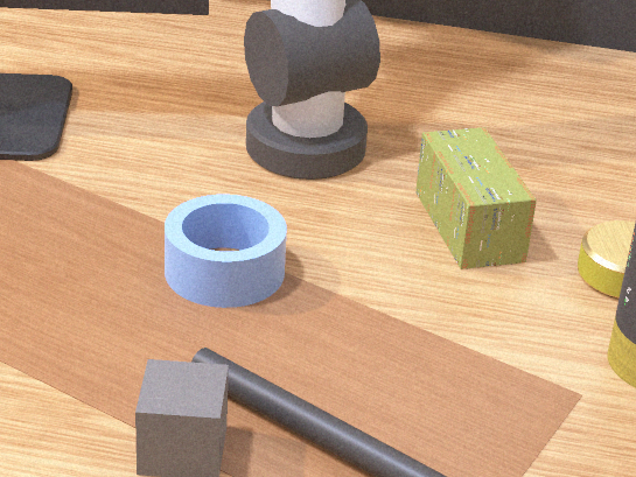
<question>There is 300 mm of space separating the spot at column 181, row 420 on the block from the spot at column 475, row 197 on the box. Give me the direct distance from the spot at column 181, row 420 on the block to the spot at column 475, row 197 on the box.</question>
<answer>300 mm.</answer>
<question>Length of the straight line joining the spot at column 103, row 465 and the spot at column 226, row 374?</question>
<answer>Approximately 89 mm.</answer>
